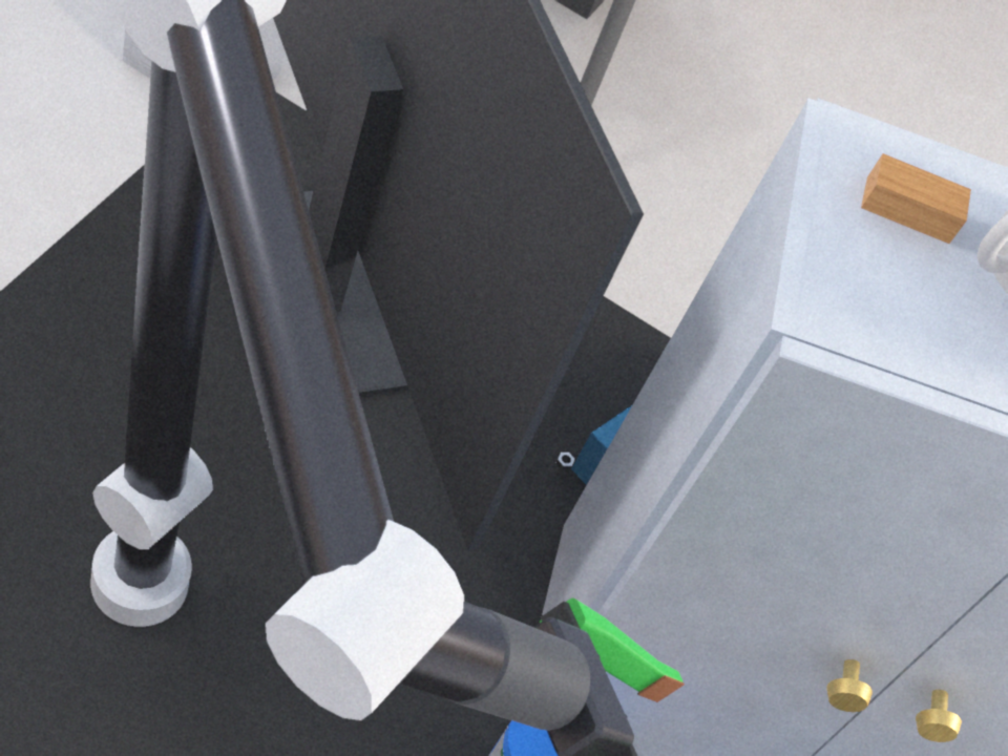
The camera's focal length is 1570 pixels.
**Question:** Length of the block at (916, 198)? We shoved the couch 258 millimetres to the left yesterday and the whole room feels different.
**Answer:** 57 millimetres

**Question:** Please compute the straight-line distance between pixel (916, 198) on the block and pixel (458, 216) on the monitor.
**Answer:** 347 millimetres

